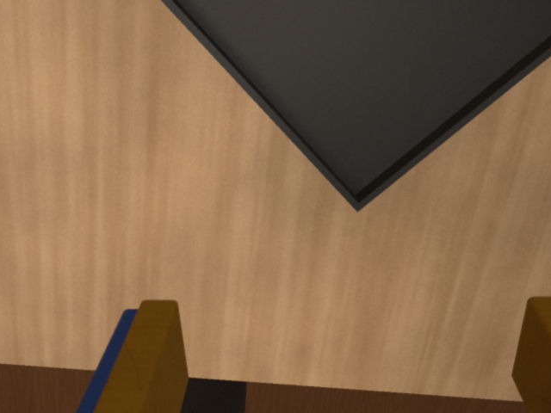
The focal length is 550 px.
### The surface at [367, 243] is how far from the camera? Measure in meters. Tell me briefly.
The camera is separated from the surface at [367, 243] by 0.25 meters.

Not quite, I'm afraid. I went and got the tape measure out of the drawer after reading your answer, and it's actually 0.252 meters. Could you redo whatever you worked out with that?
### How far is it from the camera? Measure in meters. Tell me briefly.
Along the camera's viewing axis, the surface at [367, 243] is 0.252 meters out.

